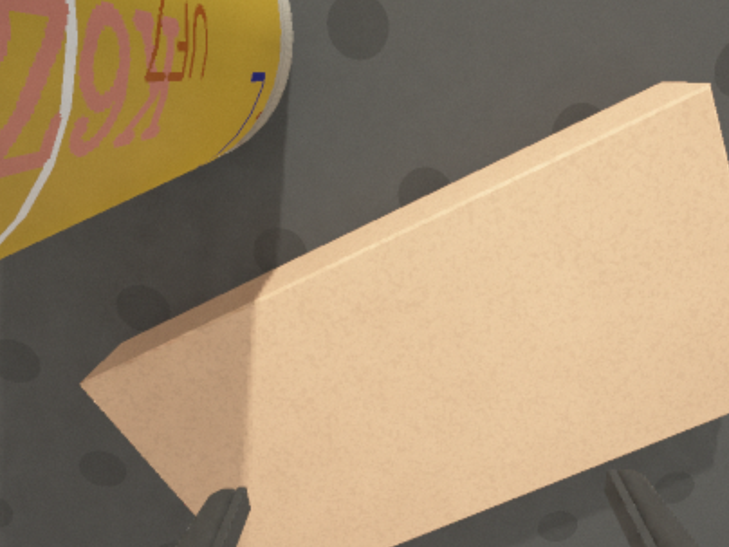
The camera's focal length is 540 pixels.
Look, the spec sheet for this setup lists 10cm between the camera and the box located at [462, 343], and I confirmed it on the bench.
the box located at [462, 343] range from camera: 10cm
